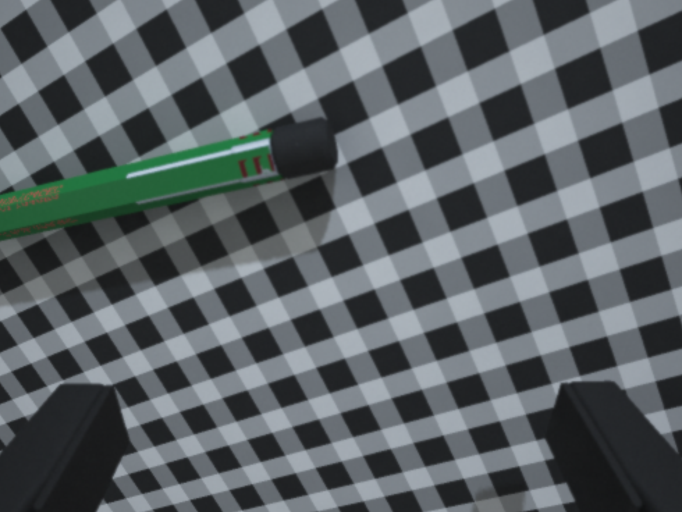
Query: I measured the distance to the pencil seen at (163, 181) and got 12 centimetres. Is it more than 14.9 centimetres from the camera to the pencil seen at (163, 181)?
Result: Nope.
